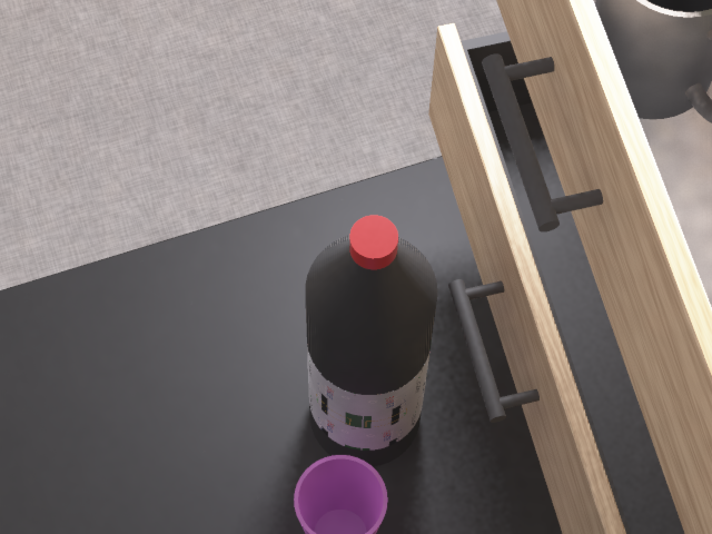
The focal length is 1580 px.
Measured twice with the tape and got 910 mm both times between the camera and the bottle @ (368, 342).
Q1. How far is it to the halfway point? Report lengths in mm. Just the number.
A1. 455

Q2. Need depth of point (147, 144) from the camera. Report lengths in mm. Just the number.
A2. 2090

